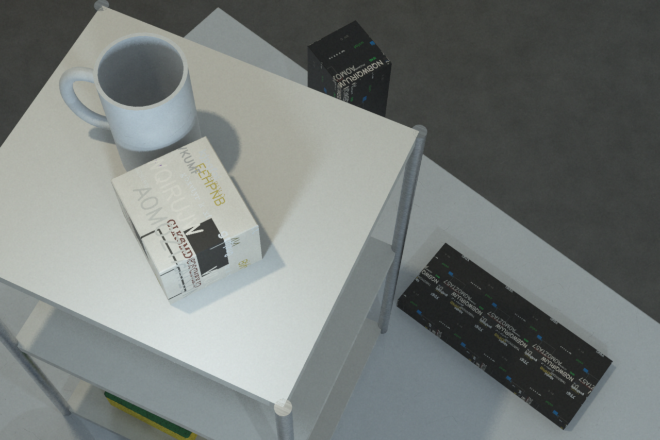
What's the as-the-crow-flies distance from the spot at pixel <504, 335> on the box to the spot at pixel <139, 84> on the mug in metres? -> about 0.608 m
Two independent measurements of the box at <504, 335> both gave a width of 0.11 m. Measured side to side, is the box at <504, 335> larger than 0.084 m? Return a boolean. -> true
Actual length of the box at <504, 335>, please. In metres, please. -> about 0.26 m
